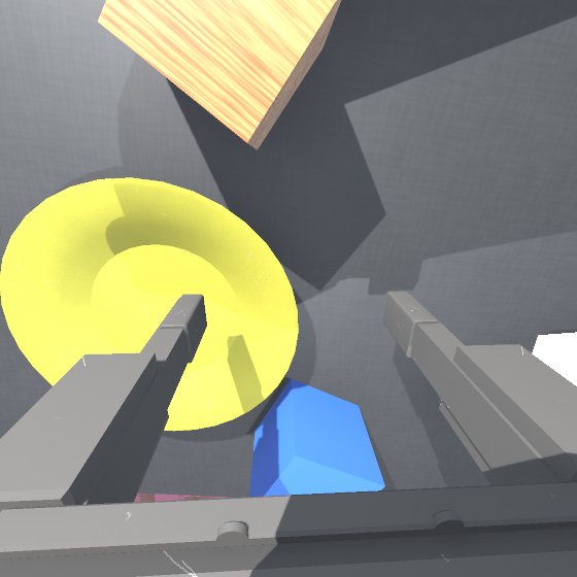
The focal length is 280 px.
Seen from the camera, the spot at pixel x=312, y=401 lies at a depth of 17.6 centimetres.
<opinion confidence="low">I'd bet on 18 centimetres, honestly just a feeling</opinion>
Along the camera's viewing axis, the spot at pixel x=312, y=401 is 17.6 centimetres out.
